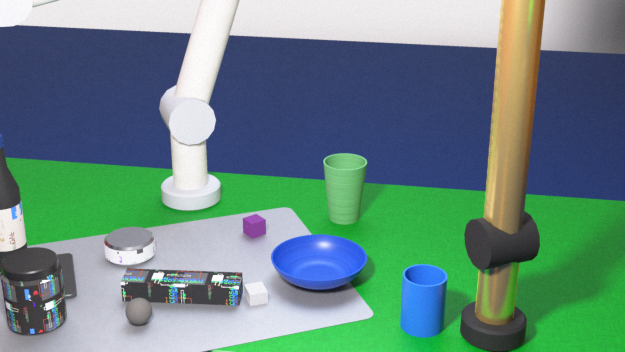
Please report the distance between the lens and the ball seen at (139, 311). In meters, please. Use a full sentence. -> The distance between the lens and the ball seen at (139, 311) is 1.35 meters.
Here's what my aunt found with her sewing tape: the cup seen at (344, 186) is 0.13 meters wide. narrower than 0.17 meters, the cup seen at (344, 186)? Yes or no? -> yes
